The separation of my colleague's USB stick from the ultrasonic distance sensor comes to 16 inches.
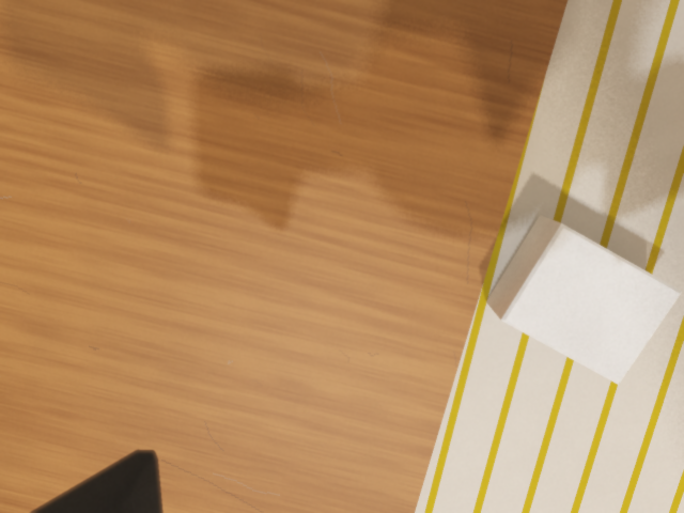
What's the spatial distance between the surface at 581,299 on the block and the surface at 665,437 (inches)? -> About 2.9 inches apart.
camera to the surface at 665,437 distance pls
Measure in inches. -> I'd estimate 8.3 inches.
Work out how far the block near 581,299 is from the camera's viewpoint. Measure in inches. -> Maybe 7.1 inches.
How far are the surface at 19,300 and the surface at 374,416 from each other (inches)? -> About 5.1 inches apart.
